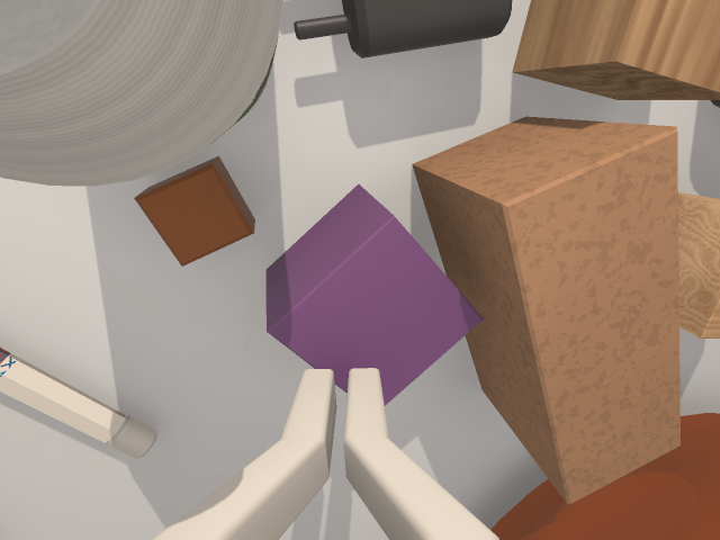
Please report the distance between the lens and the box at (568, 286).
approximately 96 millimeters
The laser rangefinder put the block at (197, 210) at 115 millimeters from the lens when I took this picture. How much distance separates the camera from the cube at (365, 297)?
approximately 106 millimeters
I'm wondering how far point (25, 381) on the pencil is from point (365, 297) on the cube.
approximately 109 millimeters
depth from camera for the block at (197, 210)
115 millimeters
